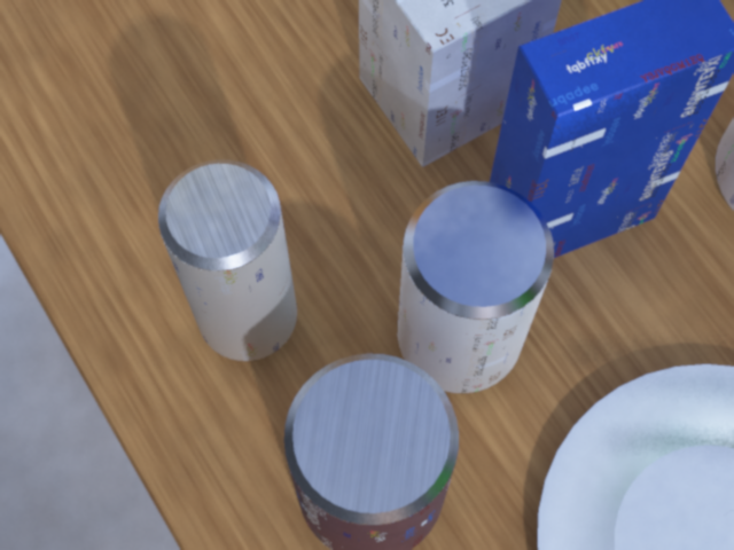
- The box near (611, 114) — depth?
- 49.4 cm
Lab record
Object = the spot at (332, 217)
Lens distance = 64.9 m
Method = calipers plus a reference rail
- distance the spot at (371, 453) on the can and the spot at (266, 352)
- 13.7 cm
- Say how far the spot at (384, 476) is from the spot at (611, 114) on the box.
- 18 cm
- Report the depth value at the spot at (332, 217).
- That 64.9 m doesn't fit this picture. I'd estimate 64.9 cm.
